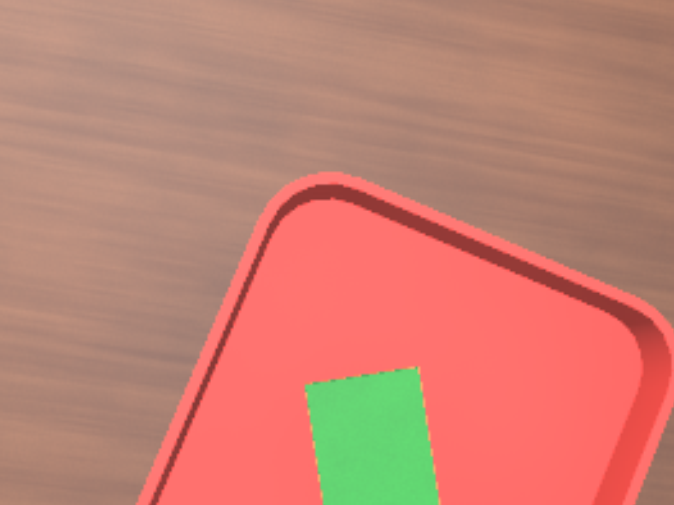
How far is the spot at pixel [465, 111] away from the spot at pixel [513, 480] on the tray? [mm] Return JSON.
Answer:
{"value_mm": 107}
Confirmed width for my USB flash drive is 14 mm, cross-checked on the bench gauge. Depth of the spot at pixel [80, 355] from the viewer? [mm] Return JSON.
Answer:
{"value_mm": 403}
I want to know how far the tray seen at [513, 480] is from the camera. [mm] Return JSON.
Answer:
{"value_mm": 400}
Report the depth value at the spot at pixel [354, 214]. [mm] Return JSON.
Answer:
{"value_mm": 405}
